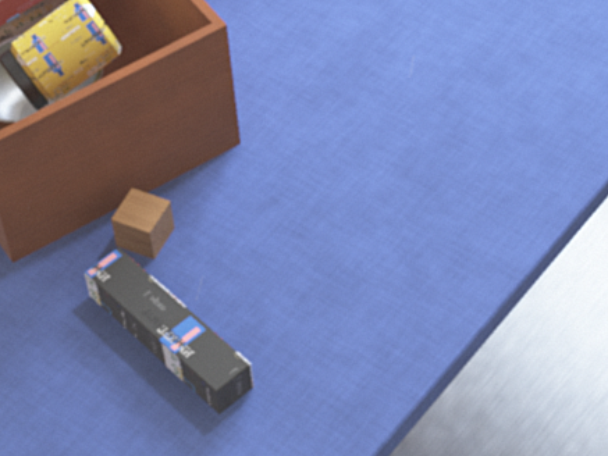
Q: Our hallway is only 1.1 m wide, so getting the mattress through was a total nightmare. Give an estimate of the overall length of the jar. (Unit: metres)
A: 0.1 m
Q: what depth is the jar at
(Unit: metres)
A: 1.81 m
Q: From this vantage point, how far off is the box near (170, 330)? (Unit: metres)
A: 1.72 m
